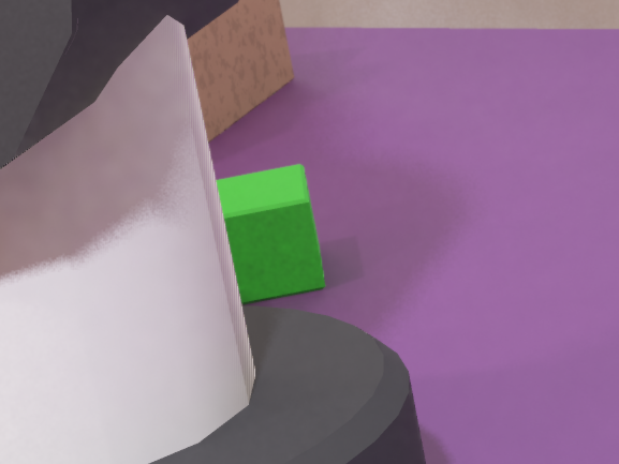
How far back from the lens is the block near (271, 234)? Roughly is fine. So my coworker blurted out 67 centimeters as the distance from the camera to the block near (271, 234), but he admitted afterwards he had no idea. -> 62 centimeters
